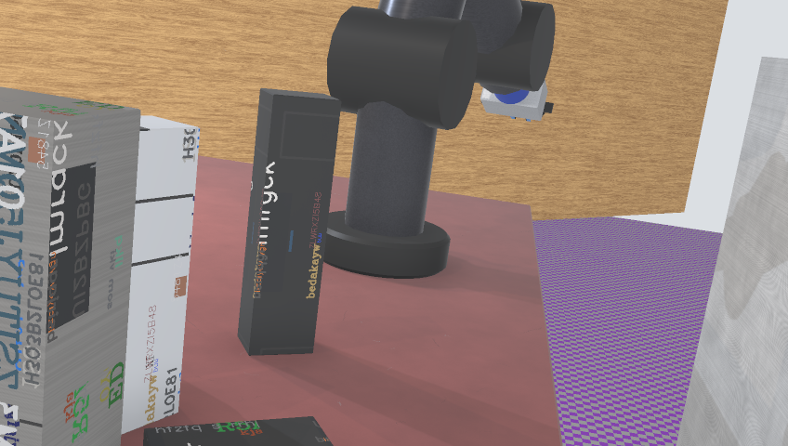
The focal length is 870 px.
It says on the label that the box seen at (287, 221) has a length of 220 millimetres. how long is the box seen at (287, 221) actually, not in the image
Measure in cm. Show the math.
True size = 22.0 cm (your figure)
There's nothing to calculate: the length is 22.0 cm.
